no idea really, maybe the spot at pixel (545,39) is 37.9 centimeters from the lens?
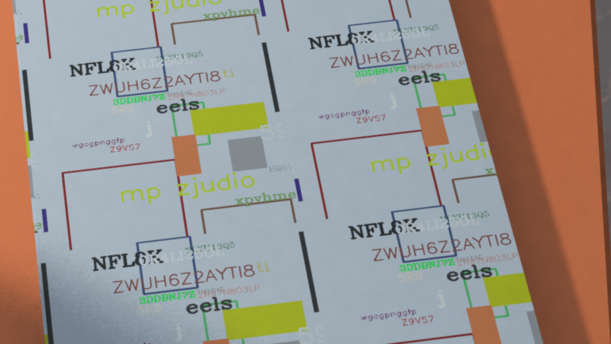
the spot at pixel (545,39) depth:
69.2 centimeters.
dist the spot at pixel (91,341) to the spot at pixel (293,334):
5.7 centimeters.
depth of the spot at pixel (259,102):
64.8 centimeters.
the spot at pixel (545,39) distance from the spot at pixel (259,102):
10.6 centimeters.
